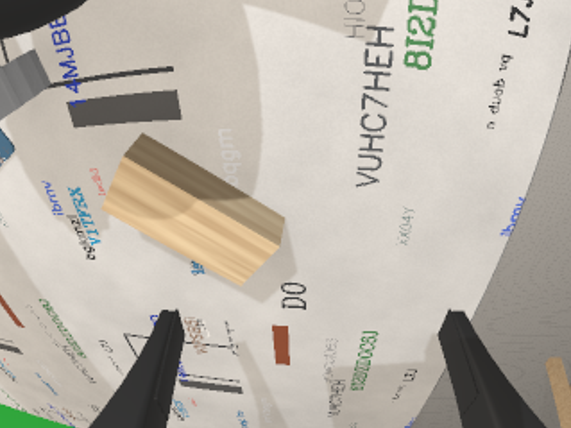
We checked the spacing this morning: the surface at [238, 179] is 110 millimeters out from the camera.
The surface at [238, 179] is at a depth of 110 millimeters.
